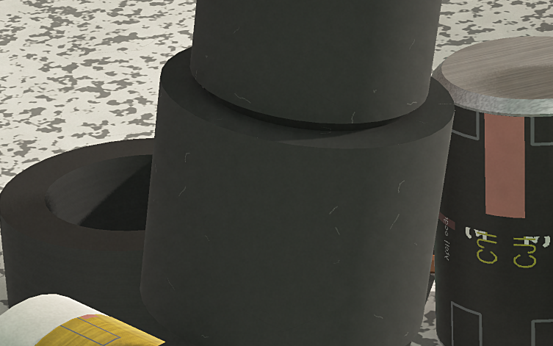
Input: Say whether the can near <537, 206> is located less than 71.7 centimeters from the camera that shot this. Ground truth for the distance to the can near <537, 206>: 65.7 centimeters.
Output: Yes
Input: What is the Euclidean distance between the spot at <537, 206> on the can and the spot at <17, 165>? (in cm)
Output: It comes to 26.3 centimeters.
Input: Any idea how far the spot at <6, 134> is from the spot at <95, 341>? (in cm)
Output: 43.5 centimeters
